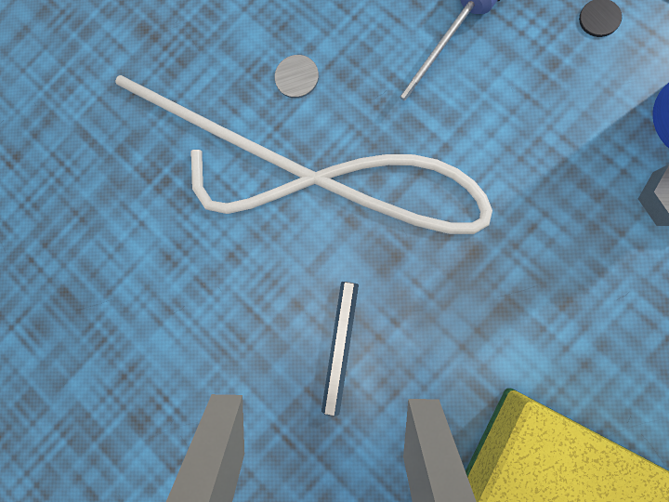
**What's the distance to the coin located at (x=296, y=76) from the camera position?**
24.3 cm

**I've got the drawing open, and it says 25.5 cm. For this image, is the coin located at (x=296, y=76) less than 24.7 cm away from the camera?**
no

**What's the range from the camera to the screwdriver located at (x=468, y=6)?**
23.9 cm

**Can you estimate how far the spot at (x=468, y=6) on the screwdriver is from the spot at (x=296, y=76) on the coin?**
9.6 cm

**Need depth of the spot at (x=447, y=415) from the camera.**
22.7 cm

